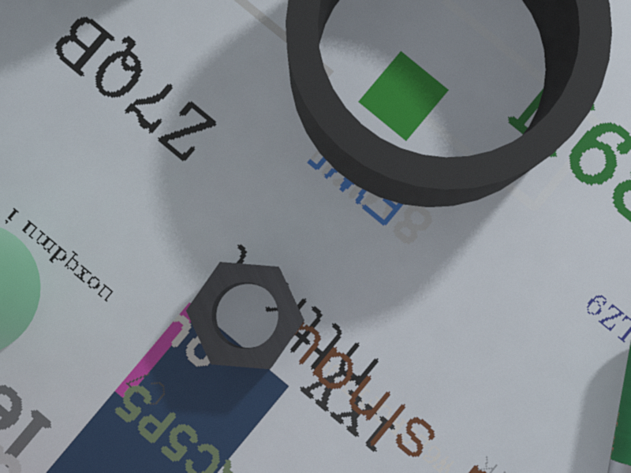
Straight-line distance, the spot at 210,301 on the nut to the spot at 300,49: 8.3 centimeters.
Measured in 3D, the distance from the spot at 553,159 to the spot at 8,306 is 18 centimeters.
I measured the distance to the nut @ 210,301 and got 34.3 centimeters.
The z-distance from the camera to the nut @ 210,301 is 34.3 centimeters.
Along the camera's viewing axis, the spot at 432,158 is 31.5 centimeters out.
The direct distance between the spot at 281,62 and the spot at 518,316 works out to 11.5 centimeters.
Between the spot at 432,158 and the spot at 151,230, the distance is 10.2 centimeters.
